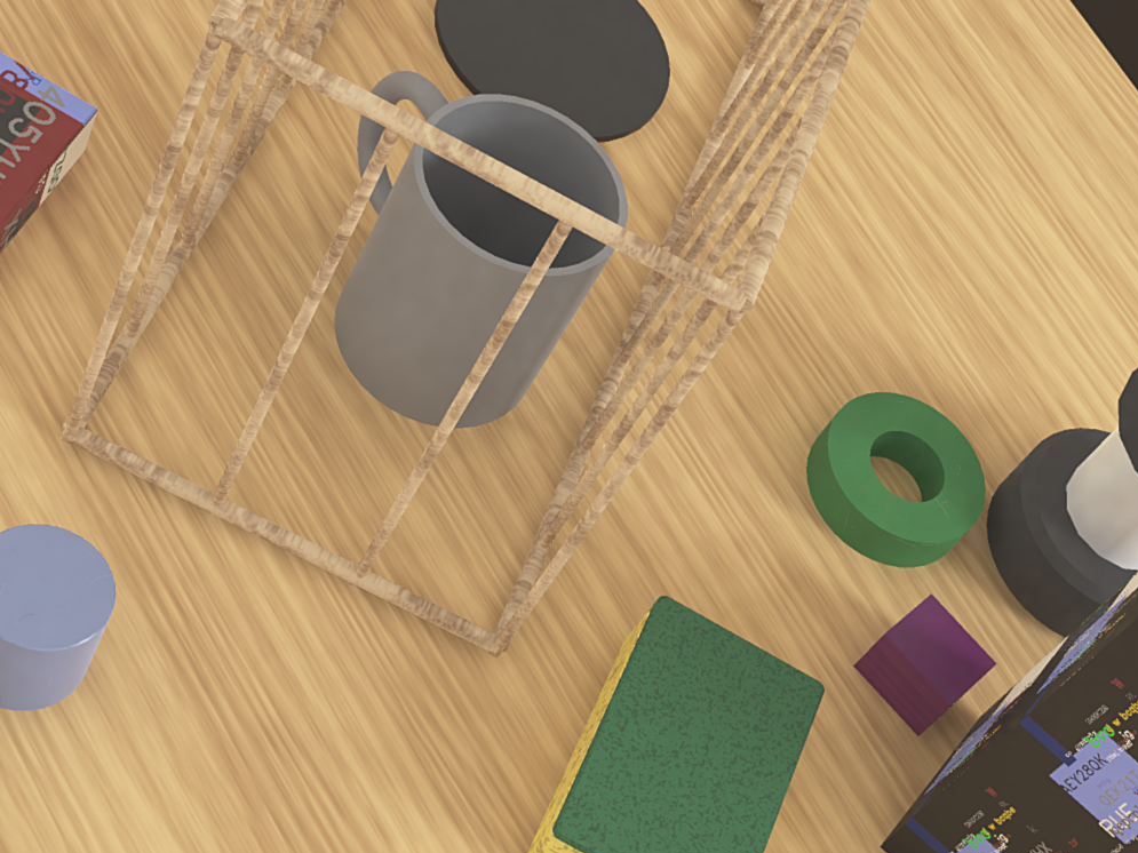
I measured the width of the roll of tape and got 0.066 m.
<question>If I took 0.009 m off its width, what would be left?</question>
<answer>0.057 m</answer>
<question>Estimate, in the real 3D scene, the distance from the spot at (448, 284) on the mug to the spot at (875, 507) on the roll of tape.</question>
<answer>0.195 m</answer>
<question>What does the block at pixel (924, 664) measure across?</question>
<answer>0.039 m</answer>
